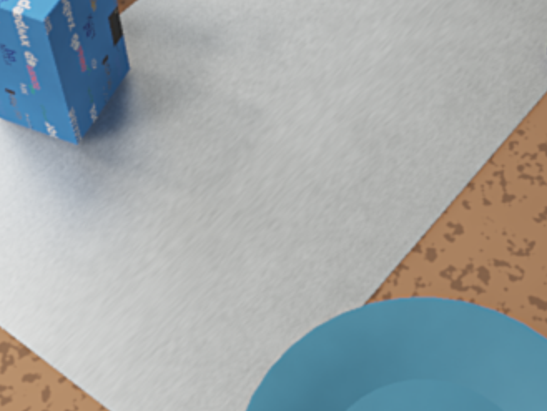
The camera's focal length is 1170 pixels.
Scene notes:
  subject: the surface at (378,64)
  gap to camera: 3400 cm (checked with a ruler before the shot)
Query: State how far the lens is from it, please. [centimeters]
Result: About 83.9 cm, going by the photo. Is 3400 cm a typo?
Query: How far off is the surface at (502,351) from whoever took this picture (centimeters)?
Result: 68.8 cm
